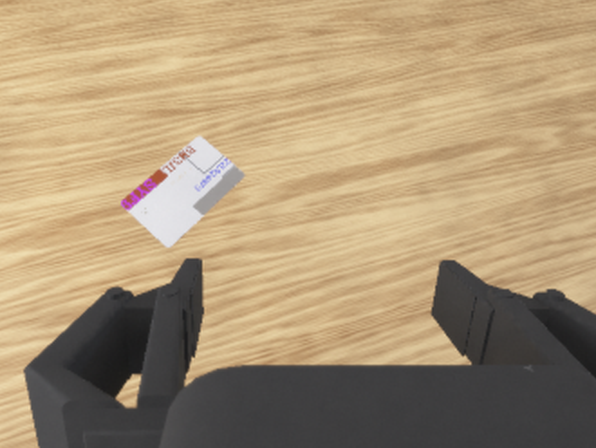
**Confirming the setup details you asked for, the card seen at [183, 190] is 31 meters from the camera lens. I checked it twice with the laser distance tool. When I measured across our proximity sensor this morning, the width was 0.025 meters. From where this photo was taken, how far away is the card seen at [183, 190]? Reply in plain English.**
I think there's been a mix-up: it looks like 0.305 meters, not 31 meters.

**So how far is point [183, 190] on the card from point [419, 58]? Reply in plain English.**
My estimate is 0.272 meters.

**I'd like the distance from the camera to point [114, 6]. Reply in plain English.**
Roughly 0.356 meters.

